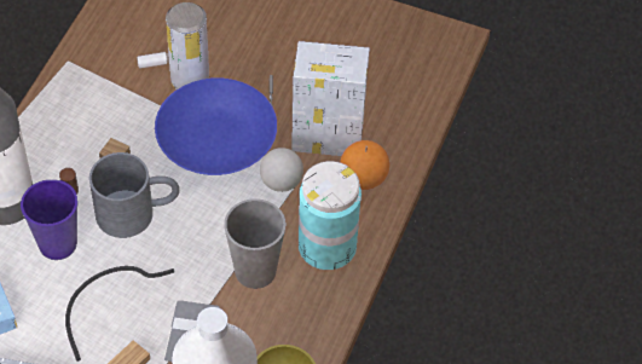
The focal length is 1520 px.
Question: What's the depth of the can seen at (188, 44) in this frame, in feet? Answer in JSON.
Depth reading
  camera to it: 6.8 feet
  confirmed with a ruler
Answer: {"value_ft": 6.8}

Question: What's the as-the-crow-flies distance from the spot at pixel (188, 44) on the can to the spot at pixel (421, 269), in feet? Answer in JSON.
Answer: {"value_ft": 2.8}

